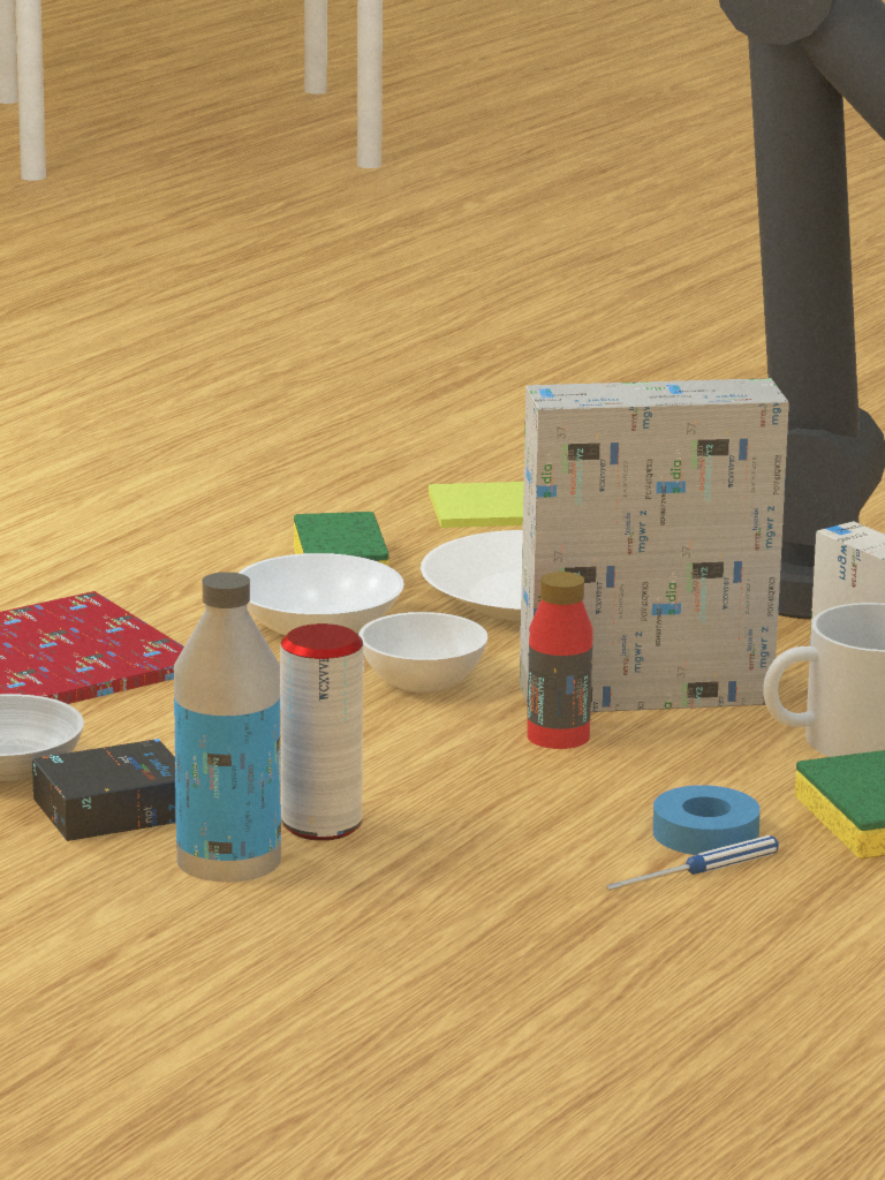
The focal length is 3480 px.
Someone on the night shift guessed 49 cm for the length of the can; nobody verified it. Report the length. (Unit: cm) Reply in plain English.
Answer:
14 cm end to end.
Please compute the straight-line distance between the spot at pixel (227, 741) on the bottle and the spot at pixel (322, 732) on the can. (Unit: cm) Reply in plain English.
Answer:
Approximately 8 cm.
